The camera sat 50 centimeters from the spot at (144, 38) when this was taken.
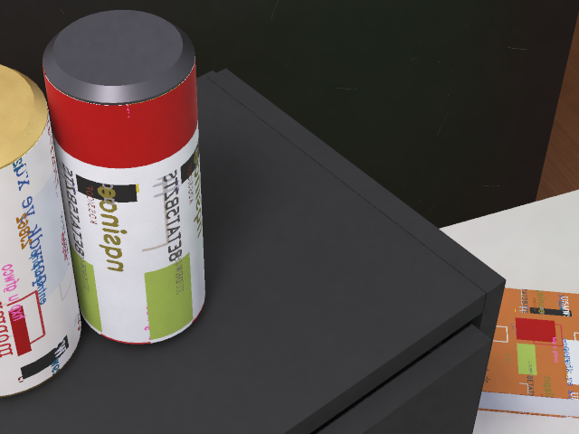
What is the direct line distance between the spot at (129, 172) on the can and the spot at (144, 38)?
I get 6 centimeters.
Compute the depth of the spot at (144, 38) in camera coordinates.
It's 50 centimeters, as stated.
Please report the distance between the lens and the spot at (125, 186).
It's 51 centimeters away.
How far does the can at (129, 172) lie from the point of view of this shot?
That's 50 centimeters.
